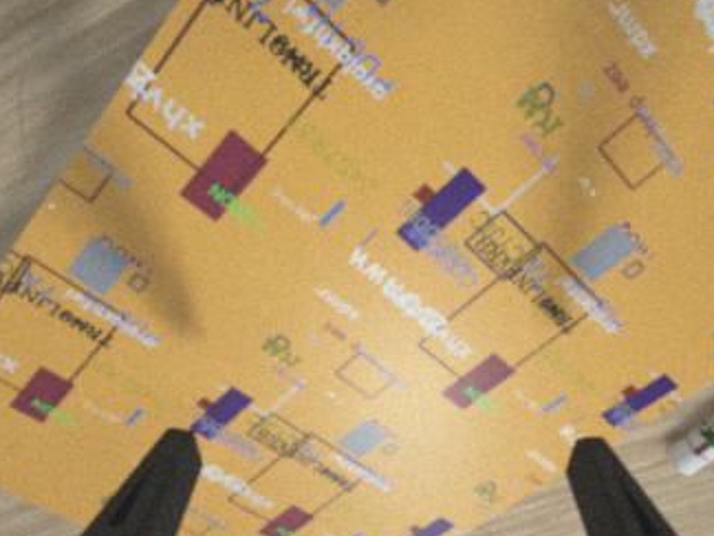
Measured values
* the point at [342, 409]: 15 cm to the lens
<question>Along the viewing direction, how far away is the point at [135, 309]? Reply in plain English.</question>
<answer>The camera is 13.4 cm from the point at [135, 309].</answer>
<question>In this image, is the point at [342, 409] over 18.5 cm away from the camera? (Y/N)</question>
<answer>N.</answer>
